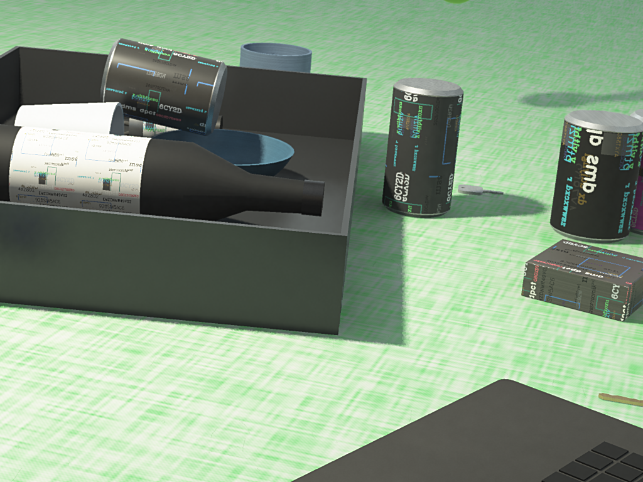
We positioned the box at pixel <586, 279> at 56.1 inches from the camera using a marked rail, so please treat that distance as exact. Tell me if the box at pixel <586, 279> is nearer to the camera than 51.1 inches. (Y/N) N
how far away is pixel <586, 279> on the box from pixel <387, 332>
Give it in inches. Going straight from pixel <586, 279> on the box to pixel <387, 332> covers 9.5 inches.
